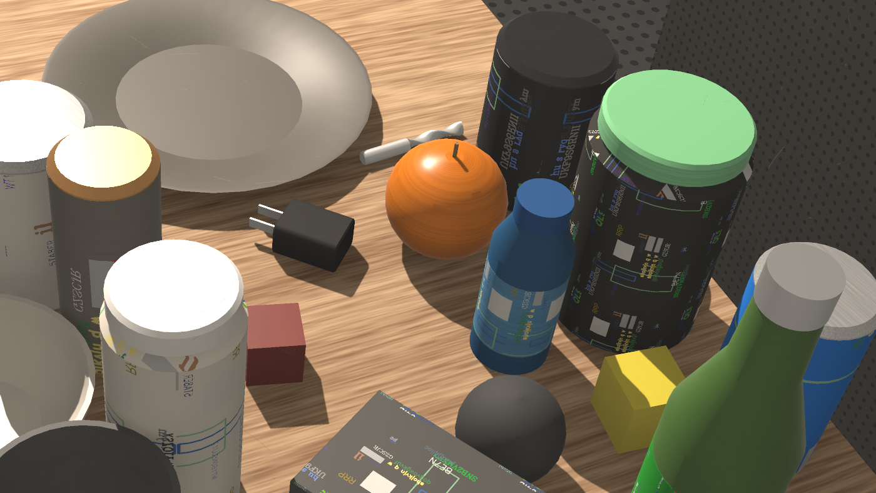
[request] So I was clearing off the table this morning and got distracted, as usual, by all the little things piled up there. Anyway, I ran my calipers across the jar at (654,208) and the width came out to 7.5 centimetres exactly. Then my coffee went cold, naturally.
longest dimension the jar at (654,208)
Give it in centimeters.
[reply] 14
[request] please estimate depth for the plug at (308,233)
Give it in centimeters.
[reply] 67.5
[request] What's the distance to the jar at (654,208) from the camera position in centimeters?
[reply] 59.7
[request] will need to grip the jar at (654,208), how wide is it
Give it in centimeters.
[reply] 7.5
